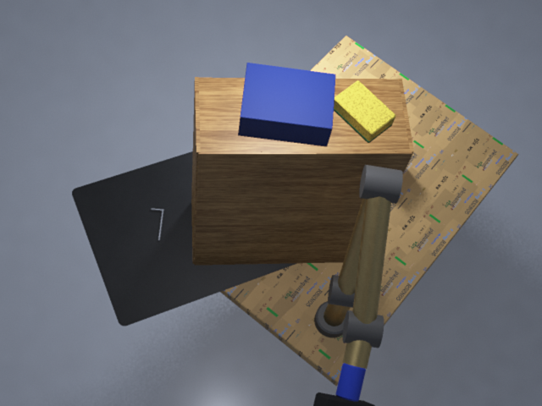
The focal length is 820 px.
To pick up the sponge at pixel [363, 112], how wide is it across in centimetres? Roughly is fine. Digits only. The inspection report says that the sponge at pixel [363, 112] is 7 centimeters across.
7
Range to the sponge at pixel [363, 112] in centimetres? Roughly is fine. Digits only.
147
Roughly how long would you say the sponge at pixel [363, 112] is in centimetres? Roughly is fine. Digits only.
11
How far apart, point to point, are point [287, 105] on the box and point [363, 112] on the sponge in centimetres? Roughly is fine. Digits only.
14
